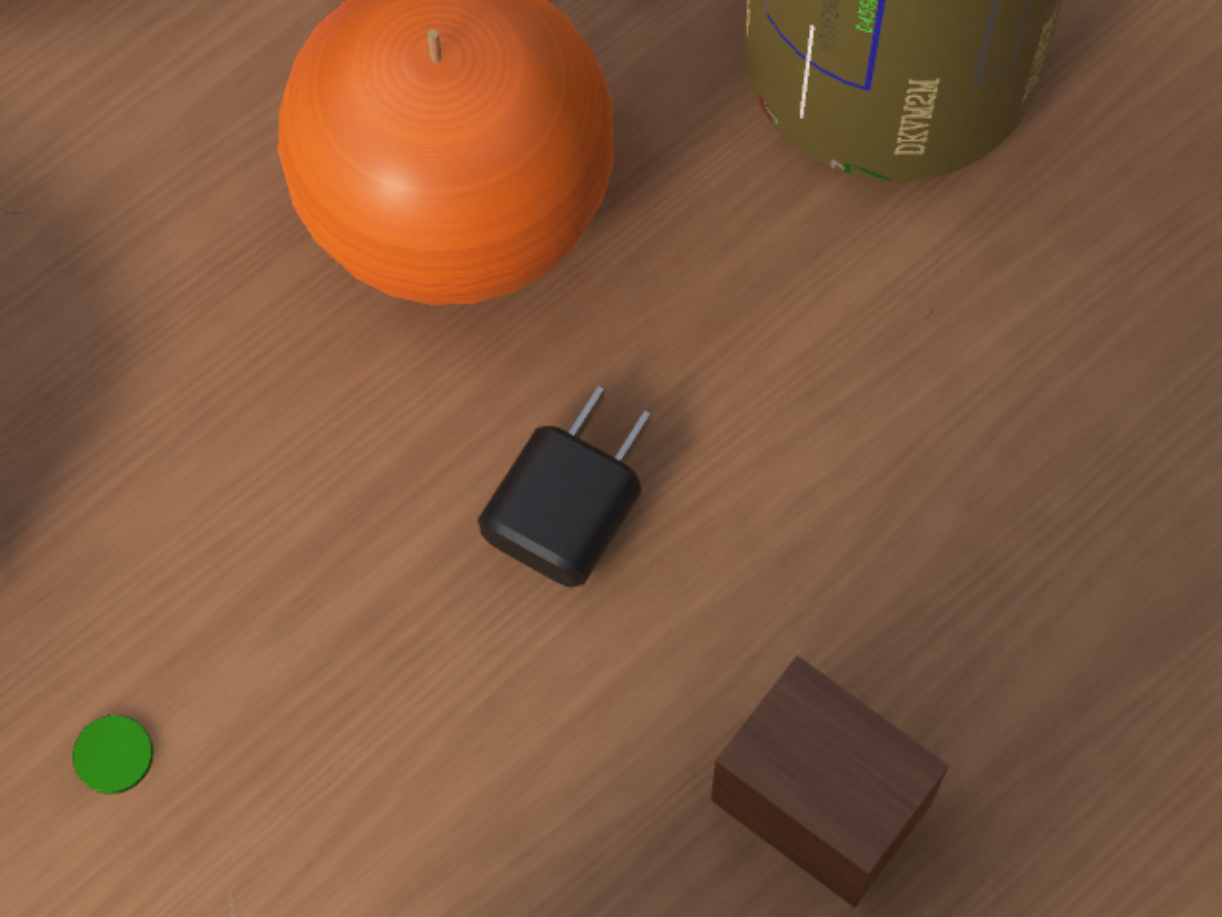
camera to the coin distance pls 58.8 centimetres
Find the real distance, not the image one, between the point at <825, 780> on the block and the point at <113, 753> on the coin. 16.5 centimetres
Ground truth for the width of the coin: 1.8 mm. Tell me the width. It looks closer to 1.8 centimetres, so I'd double-check that 1.8 mm.
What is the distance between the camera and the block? 55 centimetres
